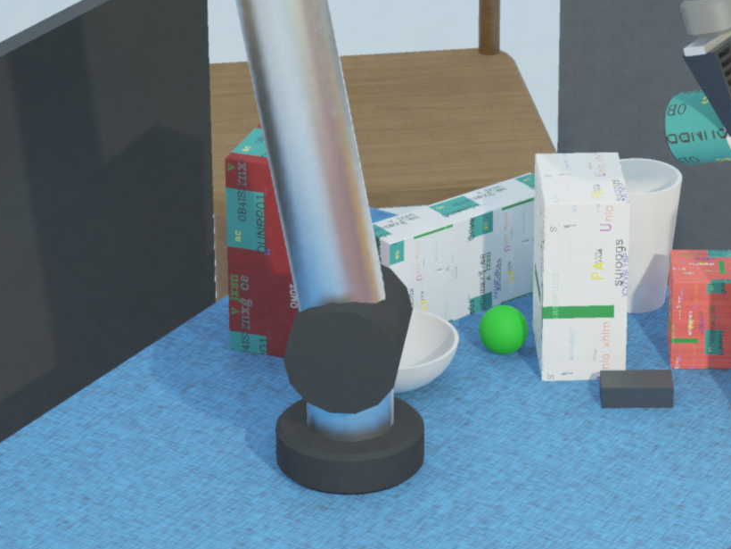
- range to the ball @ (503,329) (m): 2.93
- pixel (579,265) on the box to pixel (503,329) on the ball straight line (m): 0.1
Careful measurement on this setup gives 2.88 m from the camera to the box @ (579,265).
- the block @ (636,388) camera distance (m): 2.87
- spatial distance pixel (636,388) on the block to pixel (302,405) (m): 0.27
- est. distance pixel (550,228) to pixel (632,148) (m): 0.65
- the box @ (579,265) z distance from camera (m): 2.88
